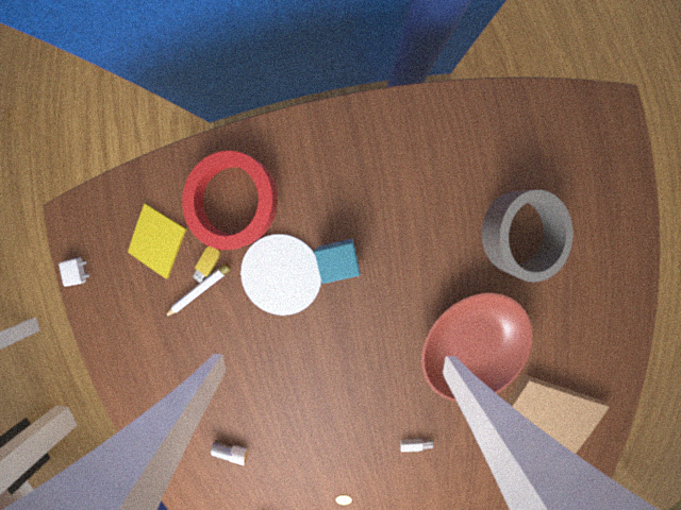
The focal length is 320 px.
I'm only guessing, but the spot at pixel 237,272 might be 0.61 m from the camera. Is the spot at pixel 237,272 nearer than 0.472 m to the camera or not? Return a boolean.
true

